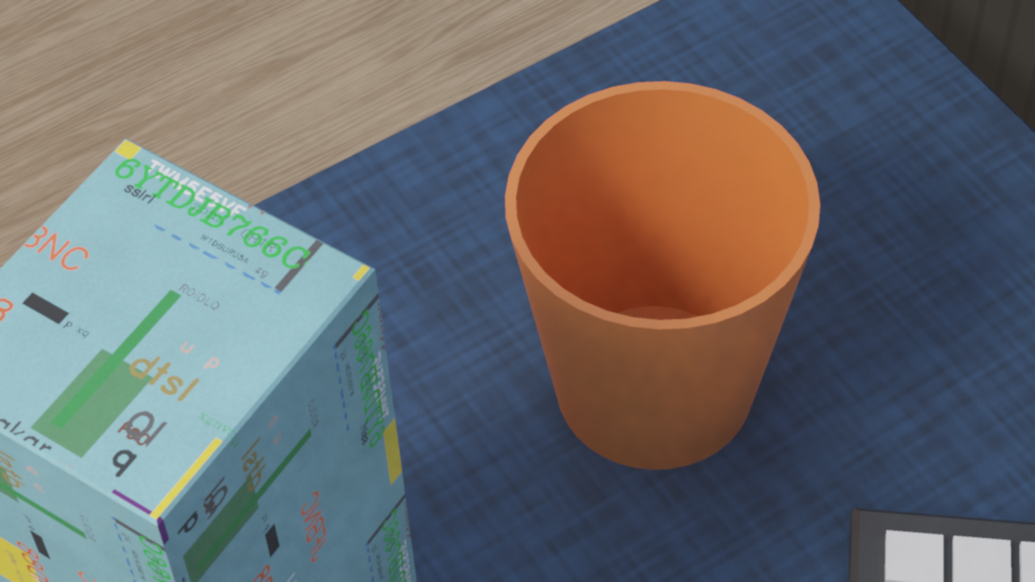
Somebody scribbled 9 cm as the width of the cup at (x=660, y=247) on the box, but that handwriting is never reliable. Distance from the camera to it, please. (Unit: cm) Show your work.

Real span ≈ 8.2 cm
Endpoints: (506, 215), (783, 320)
Span in the image = sqrt((783 - 506)^2 + (320 - 215)^2) = 296 px
Focal length ≈ 2240 px
Depth = focal length * real span / span in the image = 2240 * 8.2 / 296 = 62.1 cm
